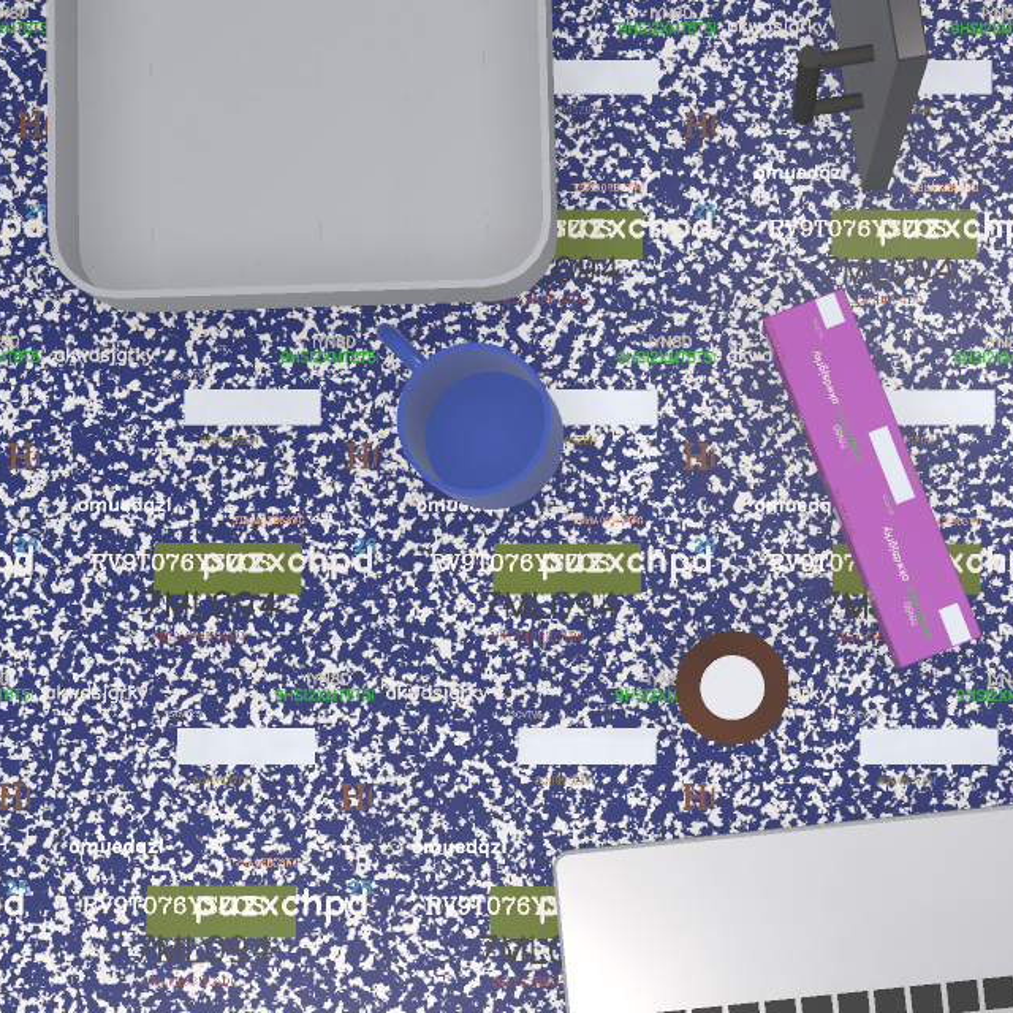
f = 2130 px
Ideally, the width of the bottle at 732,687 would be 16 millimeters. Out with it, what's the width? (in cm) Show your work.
Distance ≈ 102.8 cm
Opposite edges: (676, 686), (789, 686)
Size in pixels = 789 − 676 = 113 px
True size = distance × size in pixels ÷ focal length = 102.8 × 113 ÷ 2130 = 5.5 cm
